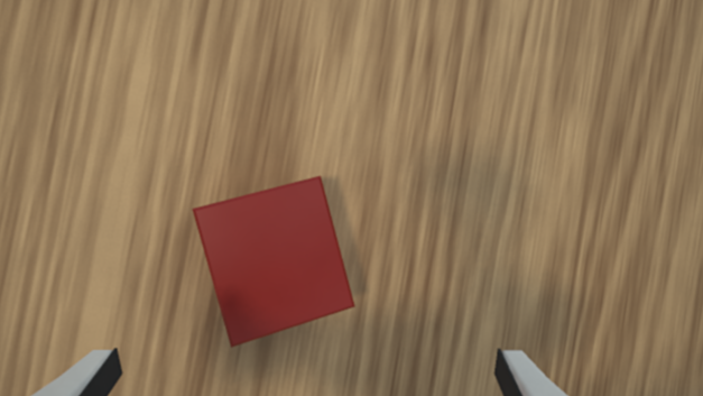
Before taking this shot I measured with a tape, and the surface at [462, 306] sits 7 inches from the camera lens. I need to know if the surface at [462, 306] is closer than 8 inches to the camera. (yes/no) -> yes
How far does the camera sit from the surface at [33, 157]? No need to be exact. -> 6 inches
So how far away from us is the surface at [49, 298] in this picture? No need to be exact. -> 6 inches
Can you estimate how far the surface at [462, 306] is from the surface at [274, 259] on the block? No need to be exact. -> 3 inches
